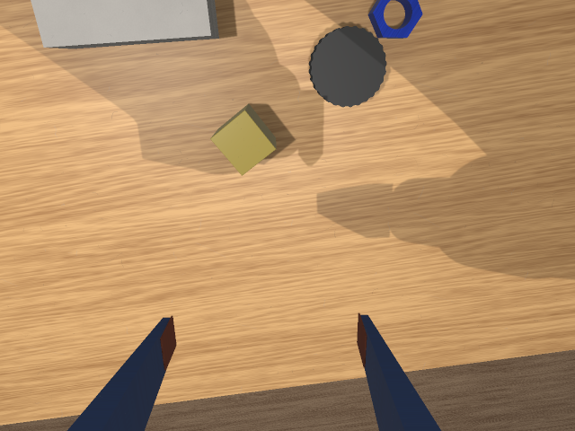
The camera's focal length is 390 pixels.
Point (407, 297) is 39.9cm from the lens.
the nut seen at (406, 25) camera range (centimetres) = 29
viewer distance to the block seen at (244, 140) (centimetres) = 28.9
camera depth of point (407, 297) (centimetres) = 39.9
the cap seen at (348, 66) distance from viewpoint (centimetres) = 29.6
